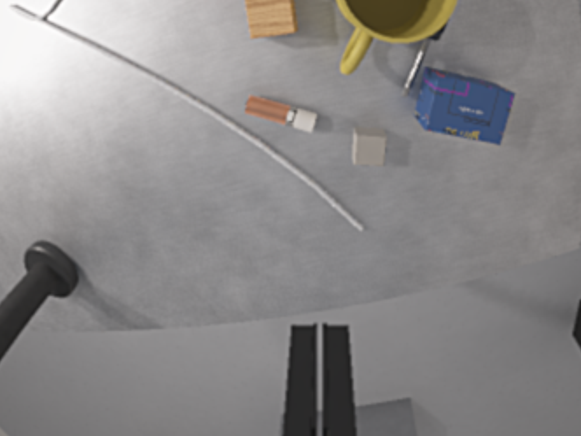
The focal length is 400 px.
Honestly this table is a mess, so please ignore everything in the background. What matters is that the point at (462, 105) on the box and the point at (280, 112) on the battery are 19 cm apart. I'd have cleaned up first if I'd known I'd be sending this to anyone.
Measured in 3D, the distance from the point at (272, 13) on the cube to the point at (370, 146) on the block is 17 cm.
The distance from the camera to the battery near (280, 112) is 41 cm.
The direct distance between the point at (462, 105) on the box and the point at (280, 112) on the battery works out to 19 cm.
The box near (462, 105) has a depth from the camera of 35 cm.
